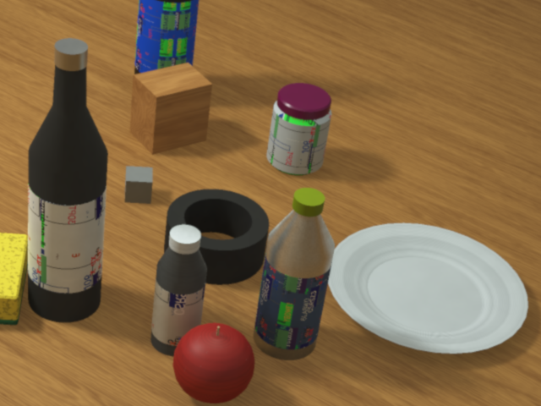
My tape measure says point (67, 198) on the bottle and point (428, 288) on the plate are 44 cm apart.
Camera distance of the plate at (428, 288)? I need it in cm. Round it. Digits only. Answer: 141
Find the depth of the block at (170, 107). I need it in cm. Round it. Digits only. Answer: 154
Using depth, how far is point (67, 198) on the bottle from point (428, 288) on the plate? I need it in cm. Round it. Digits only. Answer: 44
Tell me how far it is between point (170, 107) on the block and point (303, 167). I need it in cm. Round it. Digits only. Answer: 18
